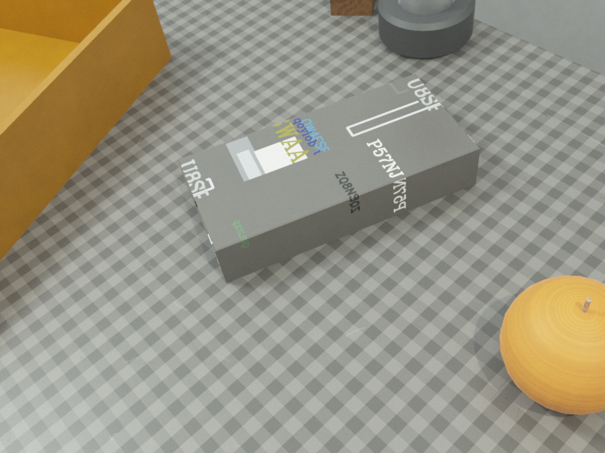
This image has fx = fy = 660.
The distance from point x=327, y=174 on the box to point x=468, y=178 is 101 mm.
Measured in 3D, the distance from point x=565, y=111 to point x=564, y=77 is 40 mm.
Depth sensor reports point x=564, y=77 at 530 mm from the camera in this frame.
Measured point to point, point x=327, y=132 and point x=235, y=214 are 94 mm apart.
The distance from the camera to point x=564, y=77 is 530 mm.
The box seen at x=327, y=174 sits 443 mm from the camera.
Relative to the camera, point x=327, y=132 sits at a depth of 470 mm.
